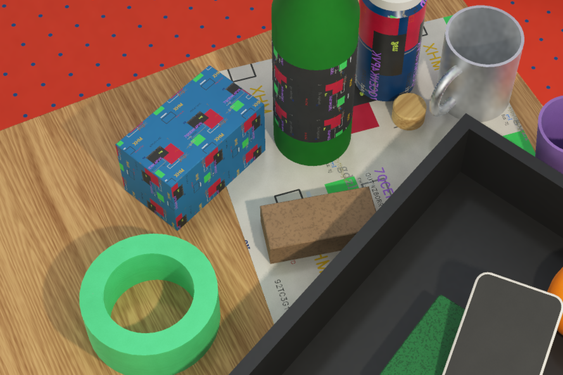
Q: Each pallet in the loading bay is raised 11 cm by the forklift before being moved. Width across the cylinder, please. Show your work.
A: Depth ≈ 119.4 cm
Endpoints: (392, 111), (425, 111)
Apparent size = 425 − 392 = 33 px
Focal length ≈ 1220 px
Physical size = depth × apparent size ÷ focal length = 119.4 × 33 ÷ 1220 = 3.2 cm
